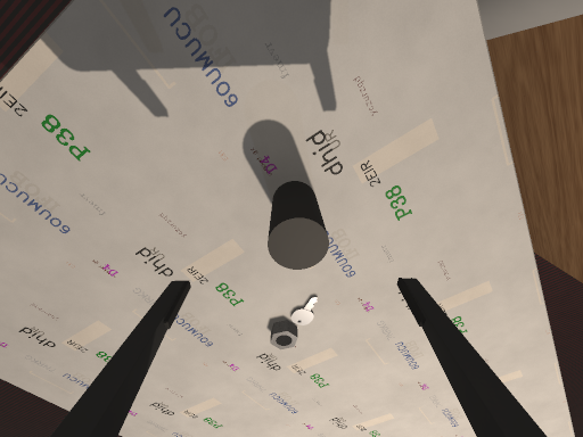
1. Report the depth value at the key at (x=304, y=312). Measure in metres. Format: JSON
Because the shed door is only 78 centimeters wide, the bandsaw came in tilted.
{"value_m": 0.245}
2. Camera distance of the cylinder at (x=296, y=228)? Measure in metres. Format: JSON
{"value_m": 0.133}
